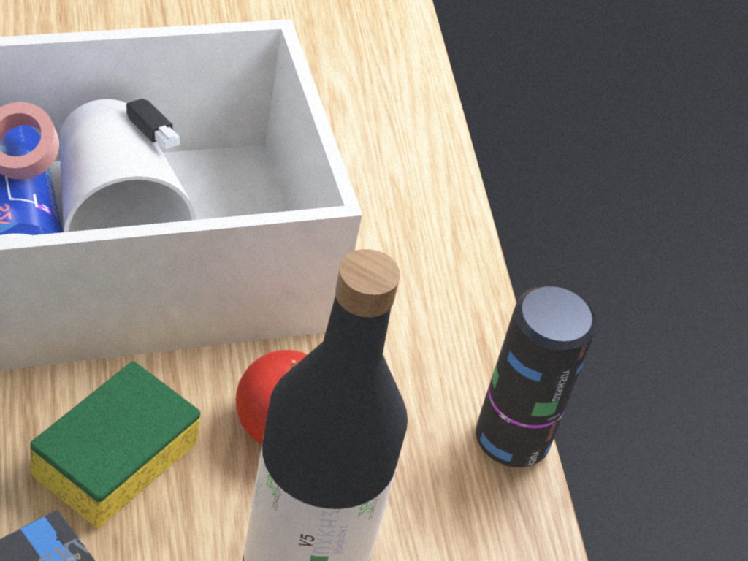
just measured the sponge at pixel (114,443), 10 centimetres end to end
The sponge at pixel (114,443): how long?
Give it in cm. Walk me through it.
True size ≈ 10.0 cm (given)
So the length is 10.0 cm.
